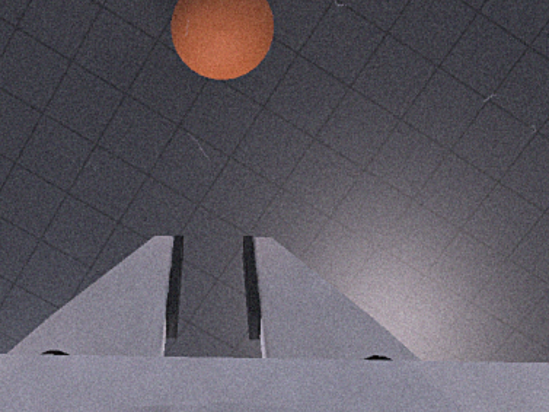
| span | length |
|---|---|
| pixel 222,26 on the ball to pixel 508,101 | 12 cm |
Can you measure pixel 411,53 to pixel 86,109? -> Straight line: 12.6 cm.
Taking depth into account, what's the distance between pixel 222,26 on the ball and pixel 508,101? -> Using the given value, 12 cm.
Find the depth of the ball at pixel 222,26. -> Depth: 24.2 cm.
